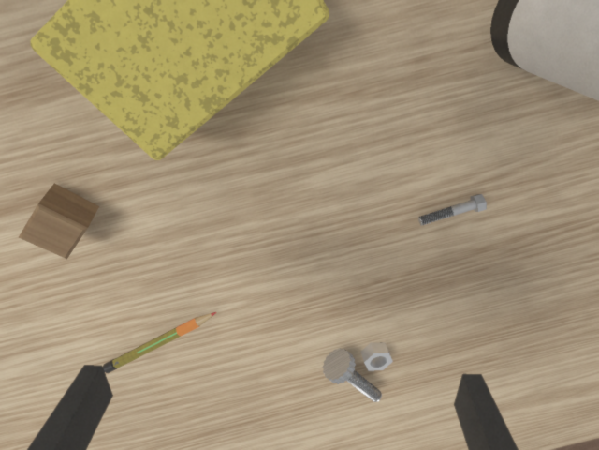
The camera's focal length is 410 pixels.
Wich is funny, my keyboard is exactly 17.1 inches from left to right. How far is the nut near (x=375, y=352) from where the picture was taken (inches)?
11.7 inches
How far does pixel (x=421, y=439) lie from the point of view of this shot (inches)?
15.4 inches
